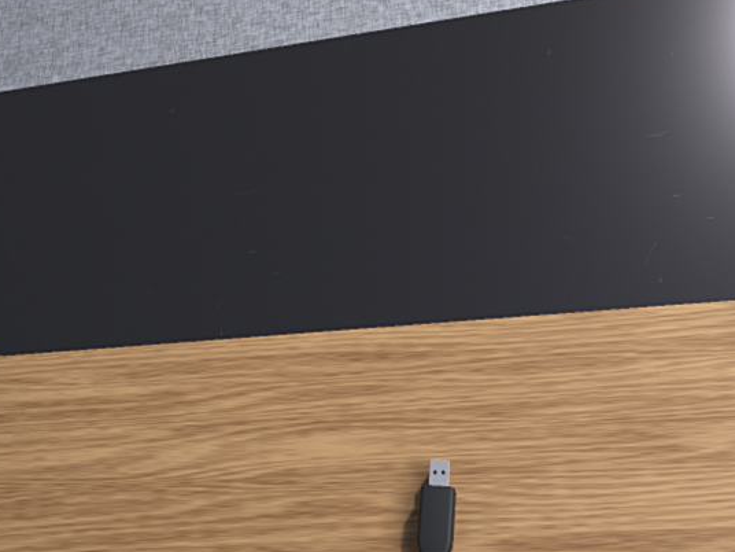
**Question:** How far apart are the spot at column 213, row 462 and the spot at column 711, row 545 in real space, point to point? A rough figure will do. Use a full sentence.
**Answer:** The distance from the spot at column 213, row 462 to the spot at column 711, row 545 is 22 cm.

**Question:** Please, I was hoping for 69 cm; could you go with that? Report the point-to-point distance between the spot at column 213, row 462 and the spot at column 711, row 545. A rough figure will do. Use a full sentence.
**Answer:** The 3D distance between the spot at column 213, row 462 and the spot at column 711, row 545 comes to 22 cm.

